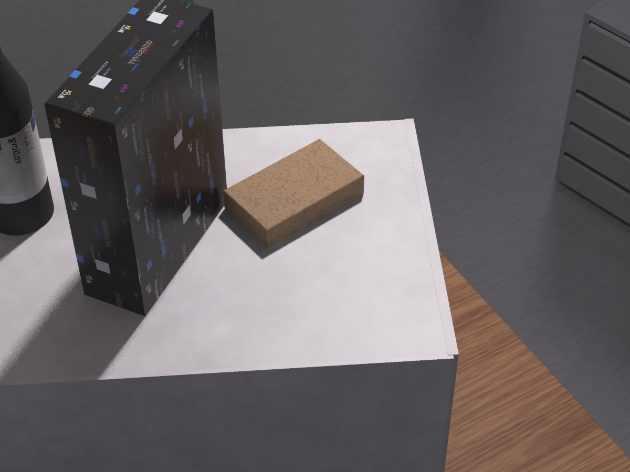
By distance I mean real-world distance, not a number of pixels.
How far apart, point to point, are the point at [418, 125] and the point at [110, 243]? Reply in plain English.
From the point at [418, 125] to the point at [110, 243] it is 1987 mm.
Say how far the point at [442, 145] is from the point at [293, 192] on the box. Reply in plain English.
A straight line from the point at [293, 192] on the box to the point at [442, 145] would be 1793 mm long.
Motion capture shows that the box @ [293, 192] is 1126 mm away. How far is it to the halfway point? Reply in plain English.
It works out to 563 mm.
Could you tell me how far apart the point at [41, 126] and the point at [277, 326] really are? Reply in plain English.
As the crow flies, the point at [41, 126] to the point at [277, 326] is 2011 mm.
